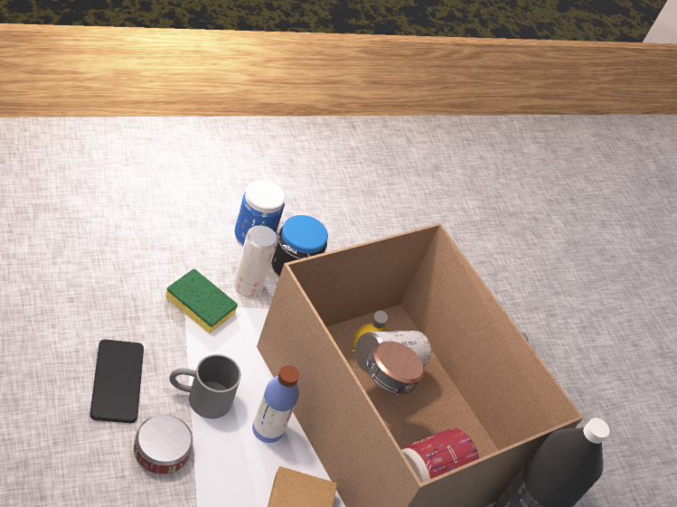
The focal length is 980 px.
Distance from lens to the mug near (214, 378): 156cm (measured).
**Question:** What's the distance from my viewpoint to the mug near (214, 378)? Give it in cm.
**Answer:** 156cm

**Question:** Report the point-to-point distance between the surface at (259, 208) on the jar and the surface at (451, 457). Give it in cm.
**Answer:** Roughly 54cm

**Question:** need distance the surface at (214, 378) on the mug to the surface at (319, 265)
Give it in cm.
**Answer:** Roughly 25cm

